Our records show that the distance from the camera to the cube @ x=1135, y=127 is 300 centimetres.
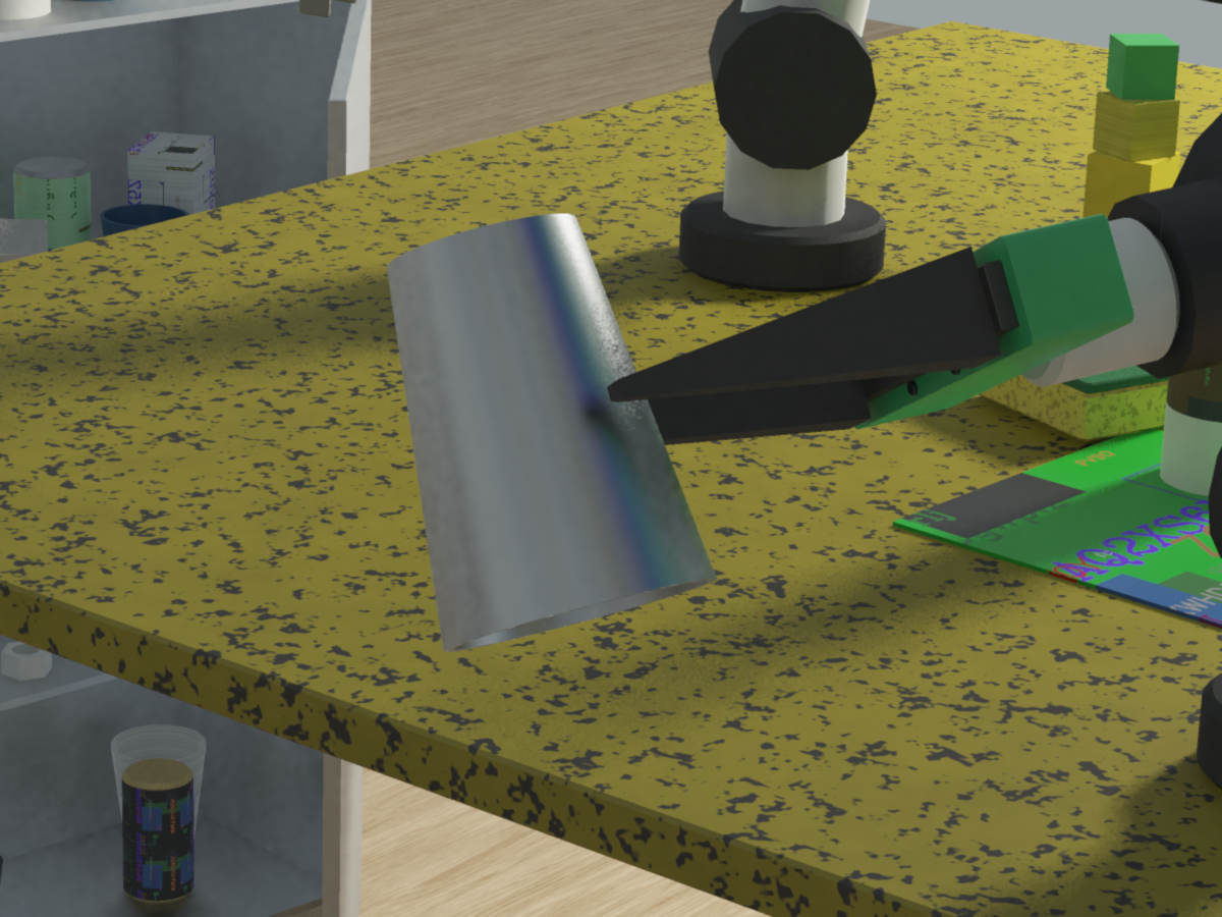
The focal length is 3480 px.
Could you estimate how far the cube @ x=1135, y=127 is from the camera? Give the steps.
Distance from the camera = 300.0 cm (from the question)
There's nothing to calculate: the depth is 300.0 cm.
